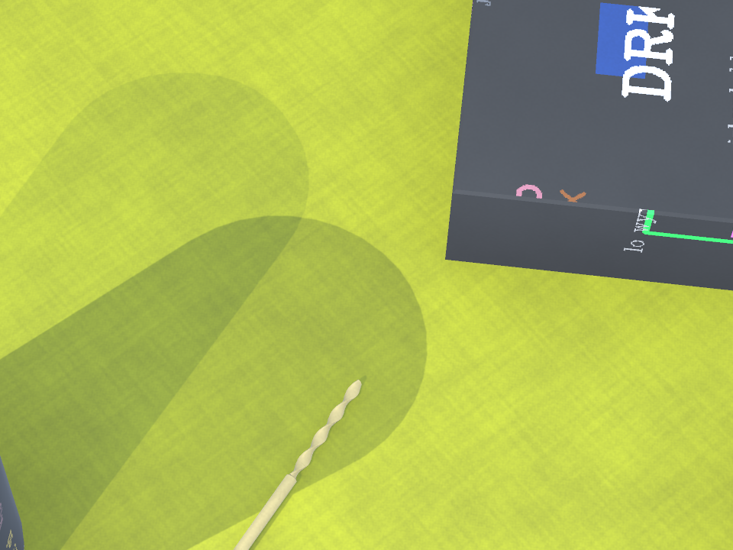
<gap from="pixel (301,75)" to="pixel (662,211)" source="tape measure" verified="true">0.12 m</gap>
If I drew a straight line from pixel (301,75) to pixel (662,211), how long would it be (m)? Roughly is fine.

0.12 m

